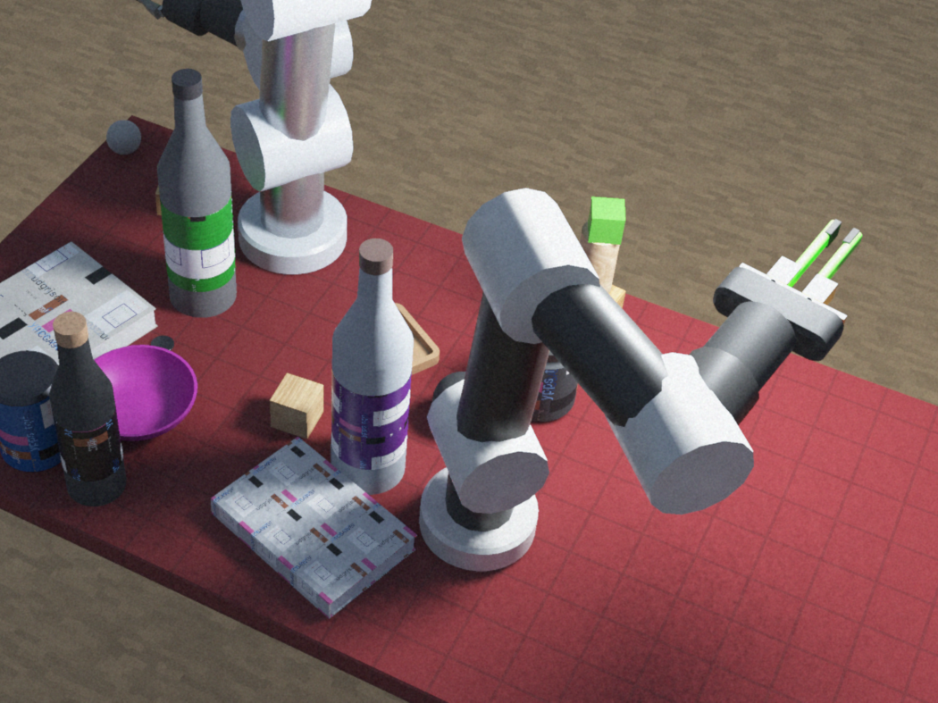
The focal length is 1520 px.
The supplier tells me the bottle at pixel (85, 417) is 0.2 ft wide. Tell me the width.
0.2 ft wide.
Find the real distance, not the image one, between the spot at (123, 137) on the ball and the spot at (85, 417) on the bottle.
Straight line: 1.9 ft.
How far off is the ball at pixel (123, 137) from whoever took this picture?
Depth: 6.4 ft.
